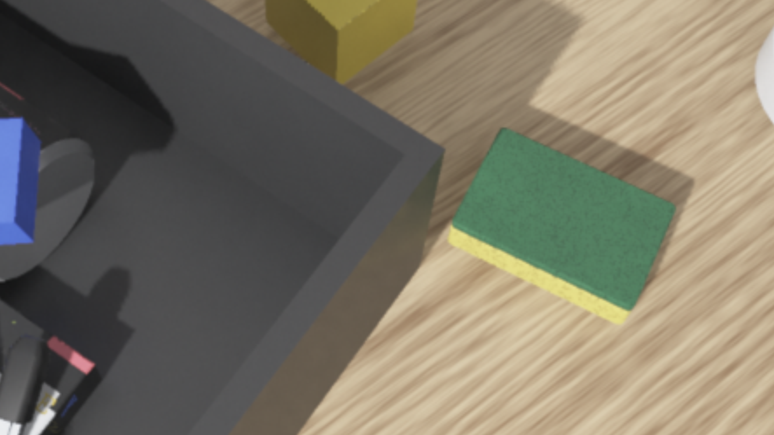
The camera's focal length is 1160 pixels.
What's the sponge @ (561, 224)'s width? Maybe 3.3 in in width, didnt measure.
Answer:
2.4 in
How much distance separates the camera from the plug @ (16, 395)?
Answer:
18.3 in
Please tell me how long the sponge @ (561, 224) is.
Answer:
3.5 in
